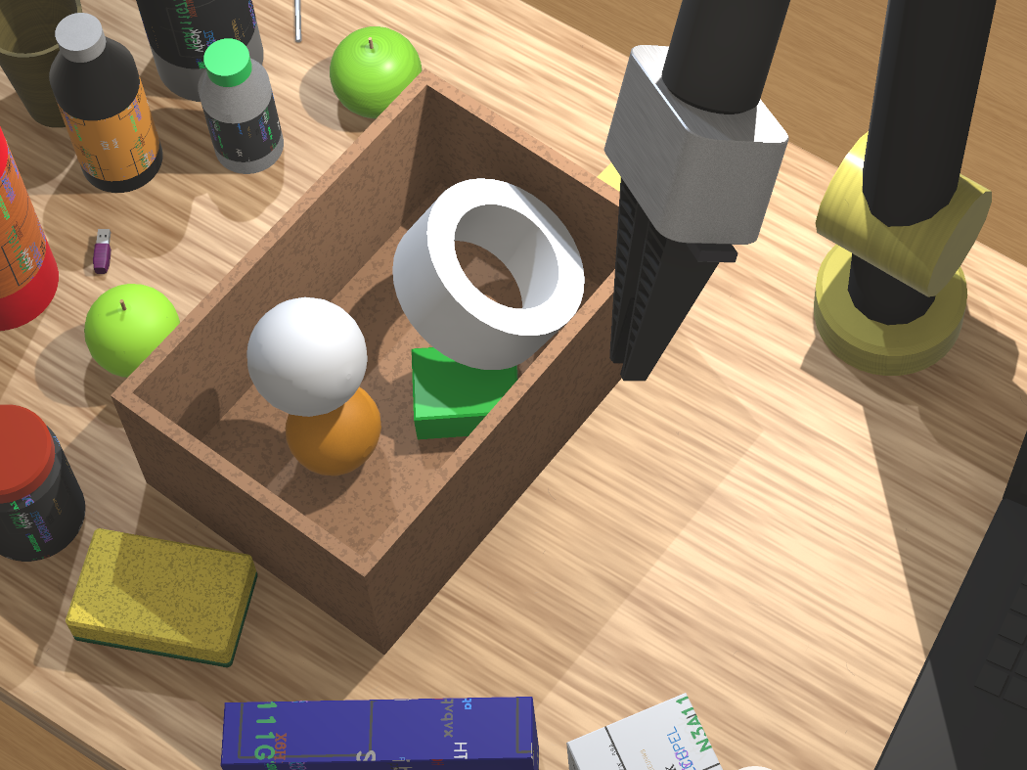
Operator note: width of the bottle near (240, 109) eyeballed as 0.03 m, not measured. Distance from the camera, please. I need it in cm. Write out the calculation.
True size ≈ 4.7 cm
Endpoints: (205, 114), (273, 97)
Size in the image = √((273 - 205)² + (114 - 97)²) = 70 px
Focal length ≈ 2520 px
Depth = focal length · true size / size in the image = 2520 · 4.7 / 70 = 169.2 cm
